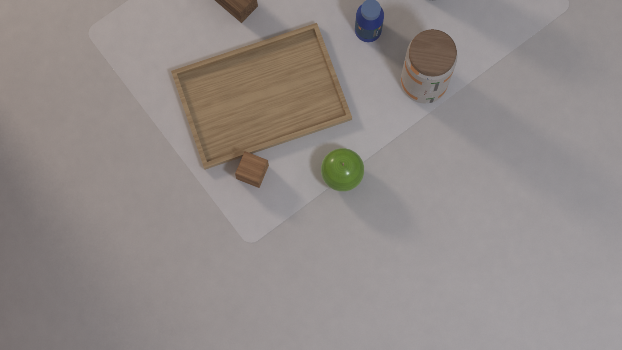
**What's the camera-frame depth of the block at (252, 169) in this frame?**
~1.86 m

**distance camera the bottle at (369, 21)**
~1.88 m

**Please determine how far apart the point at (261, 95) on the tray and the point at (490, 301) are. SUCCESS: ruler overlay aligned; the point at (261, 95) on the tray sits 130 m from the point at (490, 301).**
Roughly 0.48 m. The 130 m figure must have the wrong number or unit.

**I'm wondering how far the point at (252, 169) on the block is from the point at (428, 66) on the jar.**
~0.31 m

